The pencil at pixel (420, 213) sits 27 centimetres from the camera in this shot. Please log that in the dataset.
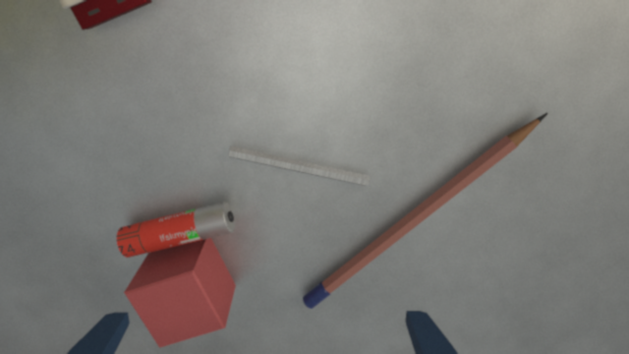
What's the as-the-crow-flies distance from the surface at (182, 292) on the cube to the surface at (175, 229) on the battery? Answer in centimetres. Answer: 3.8 centimetres
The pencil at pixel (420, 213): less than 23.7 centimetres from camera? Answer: No.
